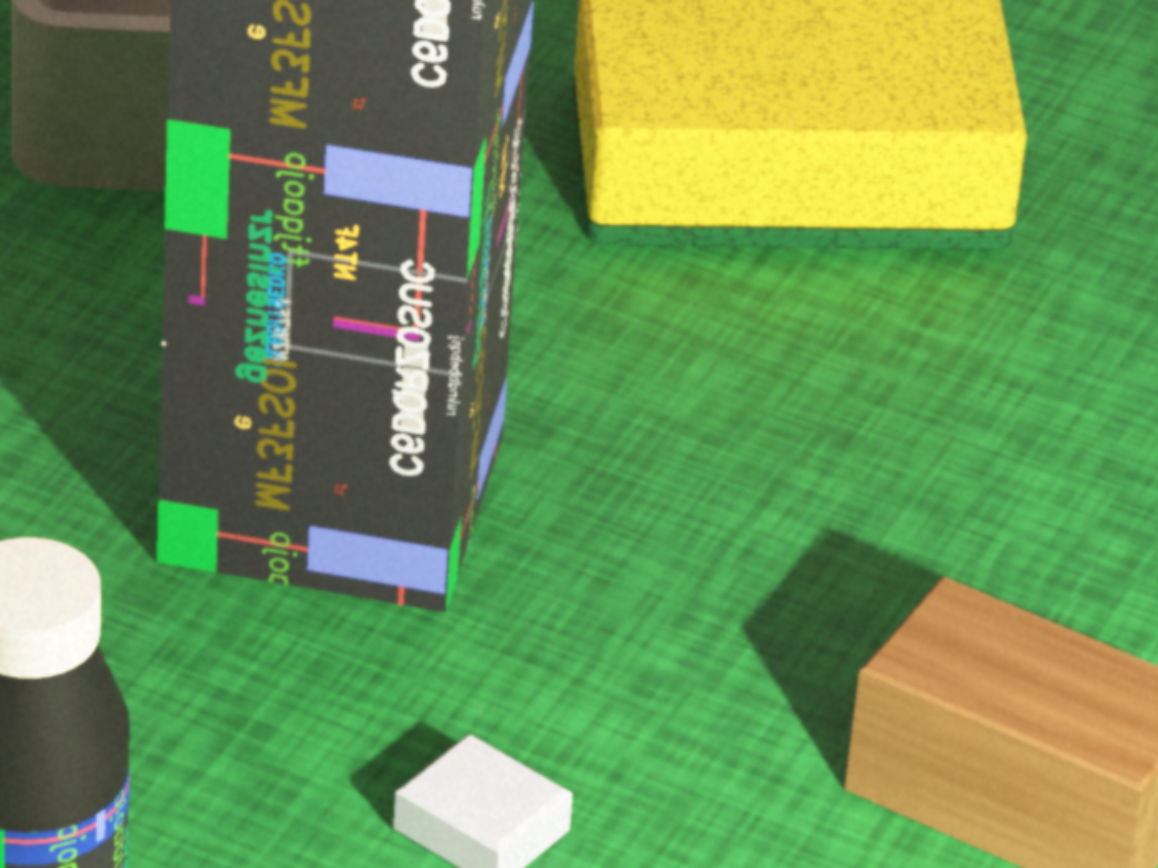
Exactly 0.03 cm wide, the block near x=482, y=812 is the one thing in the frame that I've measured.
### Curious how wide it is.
0.03 cm can't be right. It looks like about 0.03 m.

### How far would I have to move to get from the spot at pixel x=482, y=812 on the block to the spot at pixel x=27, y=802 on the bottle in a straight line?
I'd say 0.15 m.

